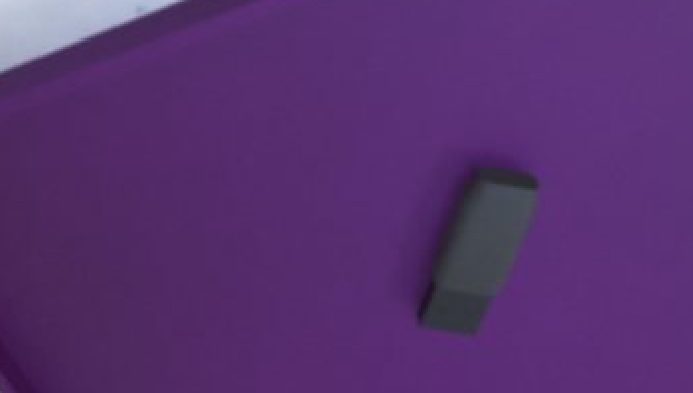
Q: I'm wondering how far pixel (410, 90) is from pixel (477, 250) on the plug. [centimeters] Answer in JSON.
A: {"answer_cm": 3.6}
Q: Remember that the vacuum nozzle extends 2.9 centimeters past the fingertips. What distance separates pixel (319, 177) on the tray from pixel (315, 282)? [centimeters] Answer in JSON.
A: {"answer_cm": 2.7}
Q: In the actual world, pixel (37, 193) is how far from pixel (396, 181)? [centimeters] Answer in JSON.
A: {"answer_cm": 7}
